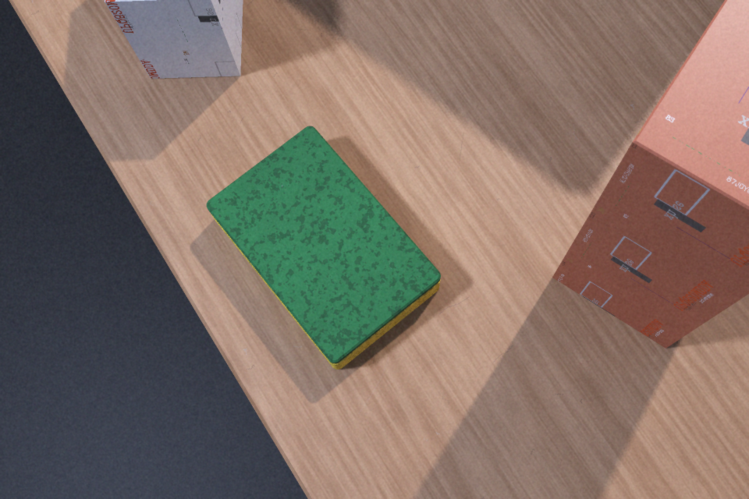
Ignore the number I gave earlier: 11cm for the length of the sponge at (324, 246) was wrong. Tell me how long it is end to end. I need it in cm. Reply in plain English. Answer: The true length of the sponge at (324, 246), not its pixel size, is 11.5cm.
